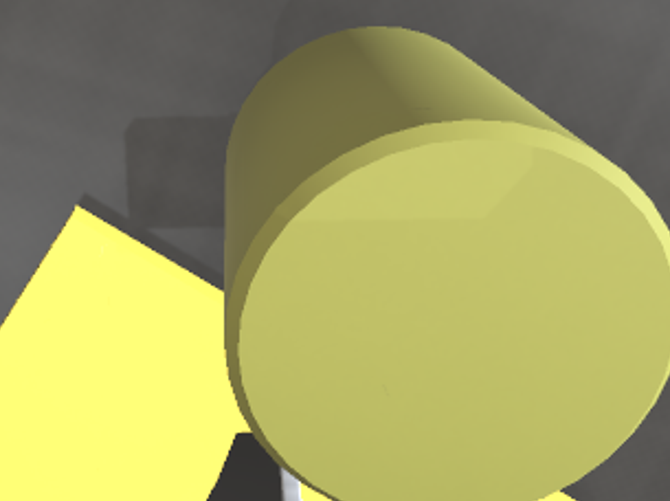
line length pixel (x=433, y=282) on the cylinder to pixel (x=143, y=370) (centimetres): 6.6
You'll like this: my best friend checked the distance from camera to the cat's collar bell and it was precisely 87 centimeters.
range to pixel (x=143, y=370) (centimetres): 12.7
